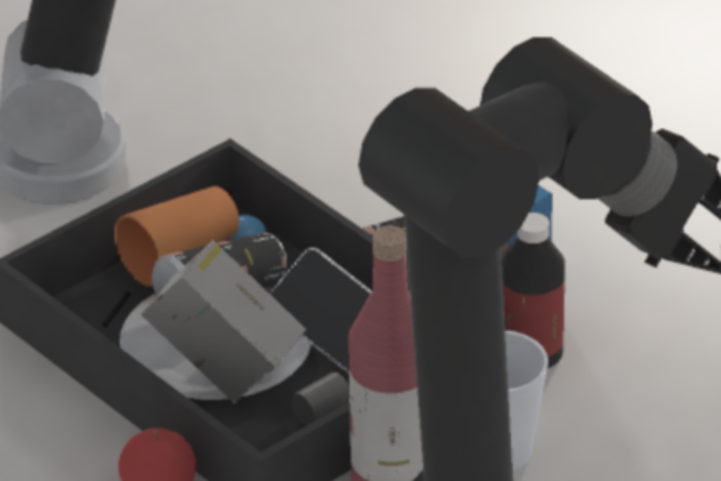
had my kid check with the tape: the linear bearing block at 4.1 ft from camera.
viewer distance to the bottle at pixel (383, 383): 12.5 ft
